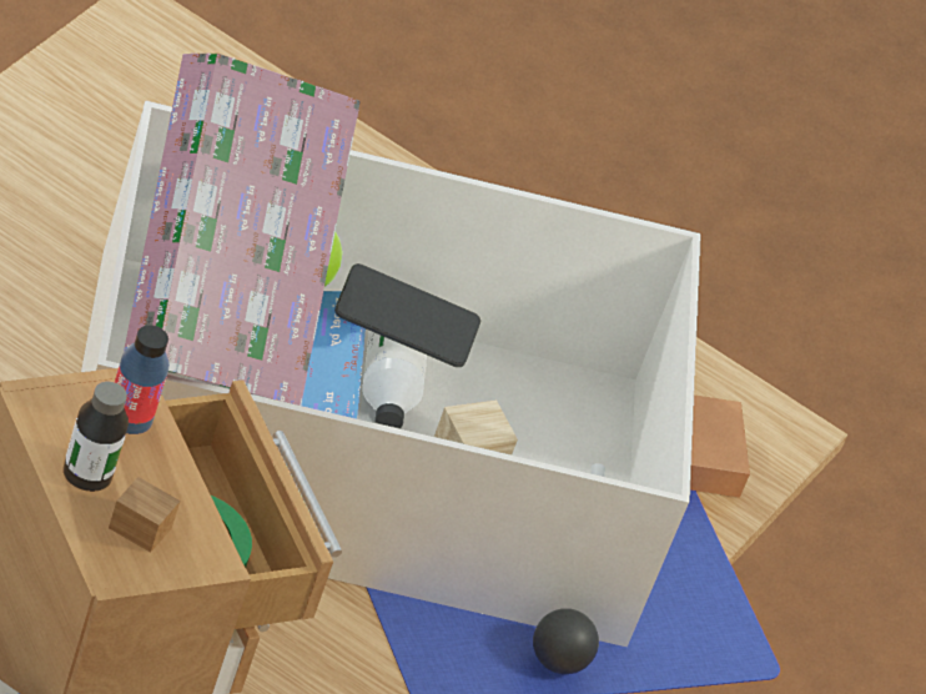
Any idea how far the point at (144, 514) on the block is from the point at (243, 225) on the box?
0.43 m
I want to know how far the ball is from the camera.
4.49 m
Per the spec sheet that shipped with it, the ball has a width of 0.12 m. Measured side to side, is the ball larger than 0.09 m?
yes
